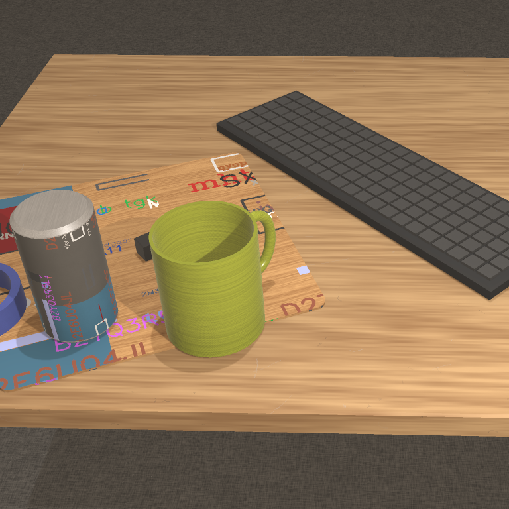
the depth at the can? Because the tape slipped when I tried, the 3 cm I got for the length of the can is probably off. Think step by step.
Actual span ≈ 13.2 cm
Edges: (45, 192), (83, 341)
Apparent span = √((83 − 45)² + (341 − 192)²) = 154 px
Focal length ≈ 800 px
Depth = focal length × actual span ÷ apparent span = 800 × 13.2 ÷ 154 = 68.6 cm
